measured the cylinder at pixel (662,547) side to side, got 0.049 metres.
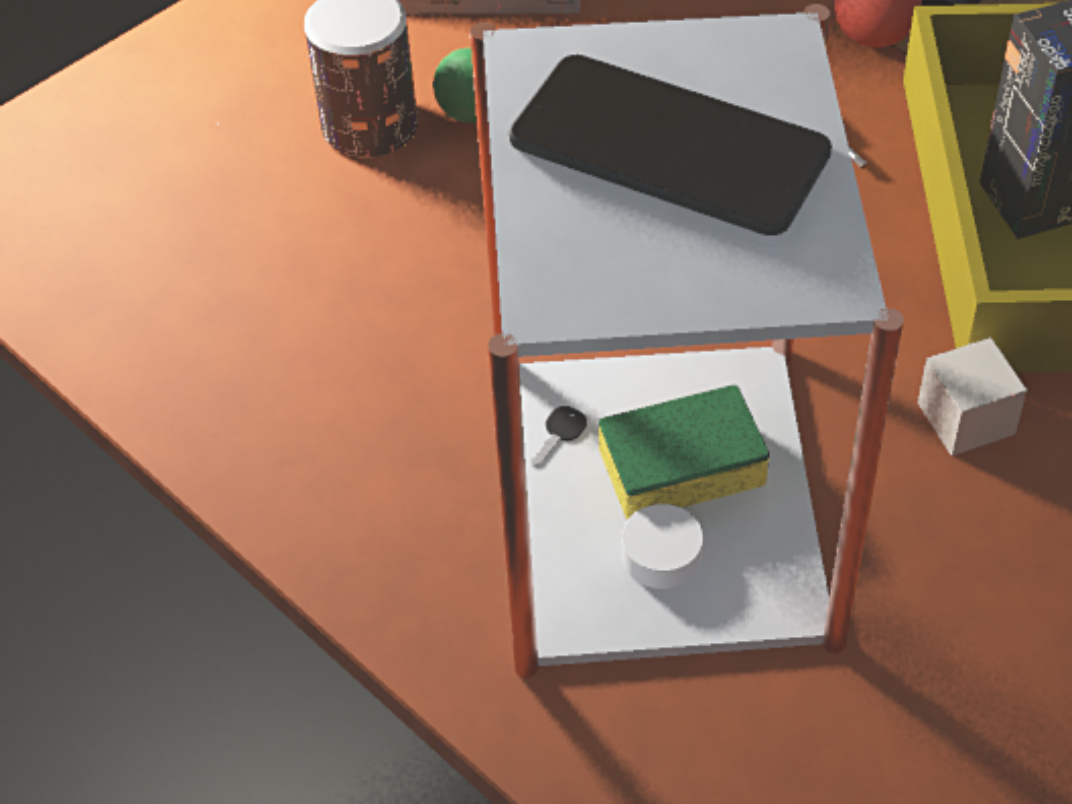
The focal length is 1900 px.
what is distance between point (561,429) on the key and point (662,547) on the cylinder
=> ~0.125 metres
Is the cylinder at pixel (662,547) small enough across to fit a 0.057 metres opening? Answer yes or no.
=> yes
